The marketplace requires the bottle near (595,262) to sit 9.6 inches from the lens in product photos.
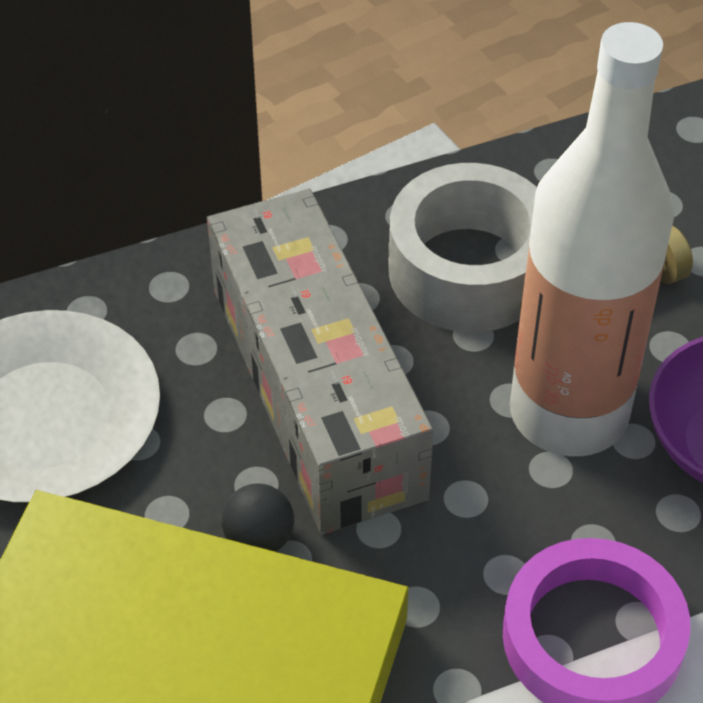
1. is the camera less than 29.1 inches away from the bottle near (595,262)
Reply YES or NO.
NO
